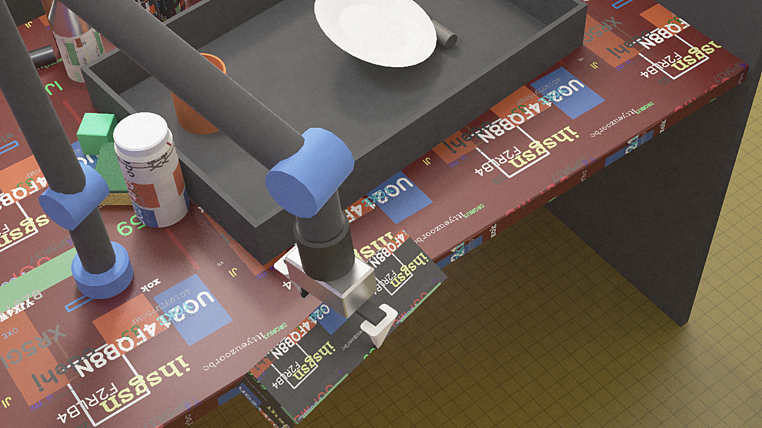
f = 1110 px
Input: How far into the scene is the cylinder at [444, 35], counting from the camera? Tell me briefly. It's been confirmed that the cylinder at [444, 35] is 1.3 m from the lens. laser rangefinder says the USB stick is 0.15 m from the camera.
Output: The depth is 1.3 m.
